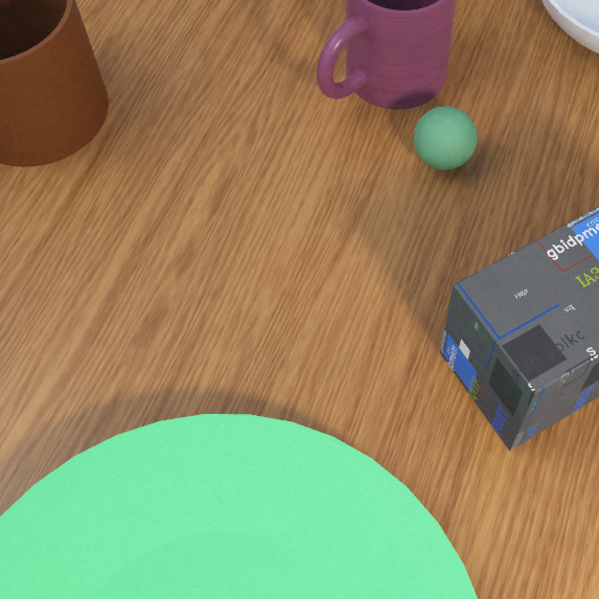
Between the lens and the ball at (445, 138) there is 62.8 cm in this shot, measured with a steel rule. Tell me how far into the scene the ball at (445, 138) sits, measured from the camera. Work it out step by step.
Depth ≈ 62.8 cm (your figure)
There's nothing to calculate: the depth is 62.8 cm.
